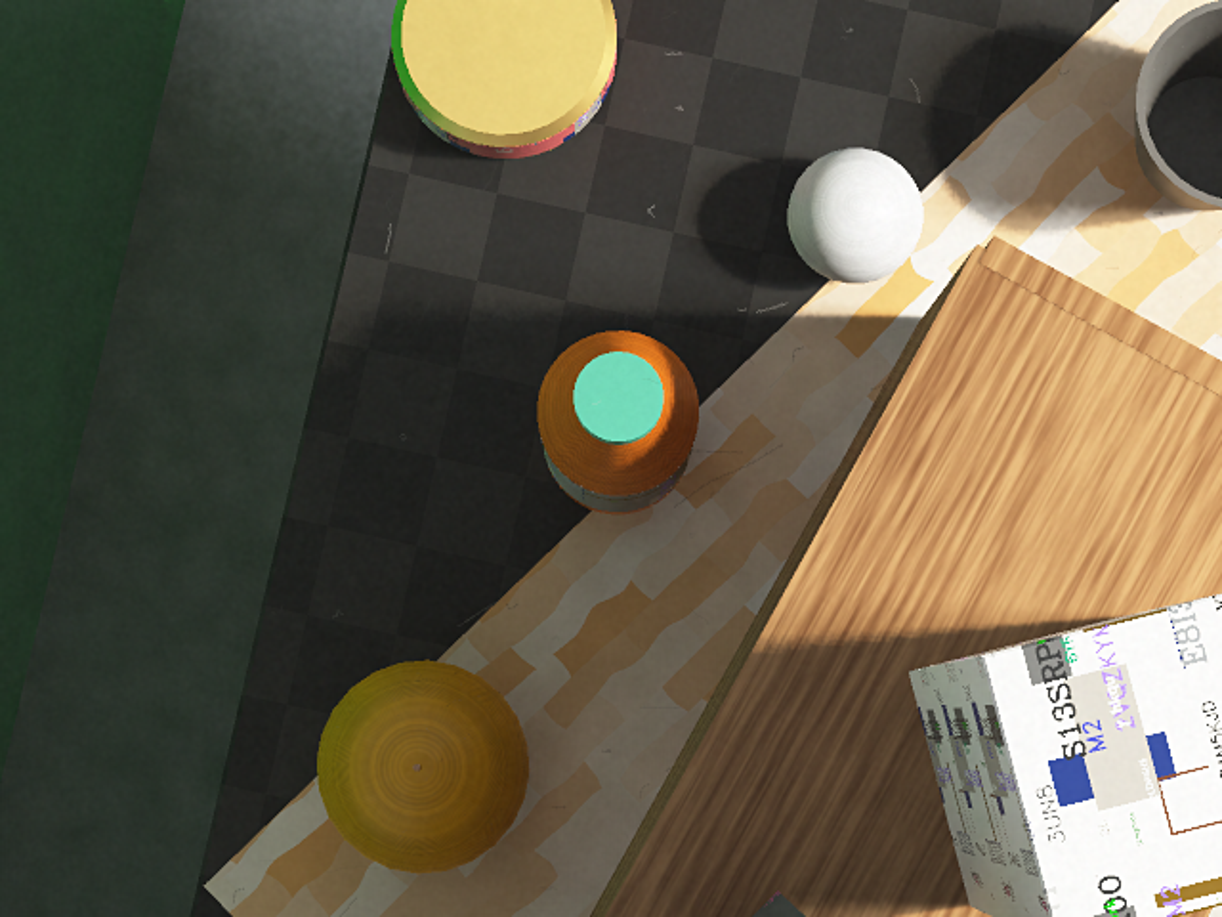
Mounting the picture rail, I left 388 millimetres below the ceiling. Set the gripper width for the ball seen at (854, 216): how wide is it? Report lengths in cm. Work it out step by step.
Distance from the camera: about 126.9 cm
Edges: (789, 216), (921, 216)
Apparent size = 921 - 789 = 132 px
Focal length: about 3400 px
Real size = distance from the camera * apparent size / focal length = 126.9 * 132 / 3400 = 4.9 cm
